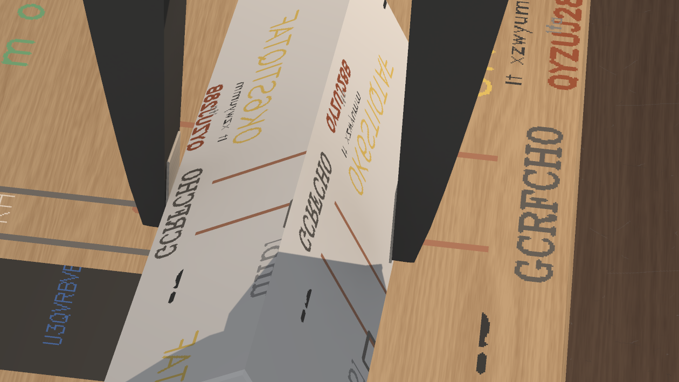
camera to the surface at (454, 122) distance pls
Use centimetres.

62.1 cm from the camera.

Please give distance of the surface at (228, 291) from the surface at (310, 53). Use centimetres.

My estimate is 10.3 cm.

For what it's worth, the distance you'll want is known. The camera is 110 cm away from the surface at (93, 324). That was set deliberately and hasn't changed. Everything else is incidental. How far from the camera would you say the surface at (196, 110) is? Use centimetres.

The camera is 120.5 cm from the surface at (196, 110).

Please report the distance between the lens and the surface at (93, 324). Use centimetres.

110 cm, going by the figure you gave.

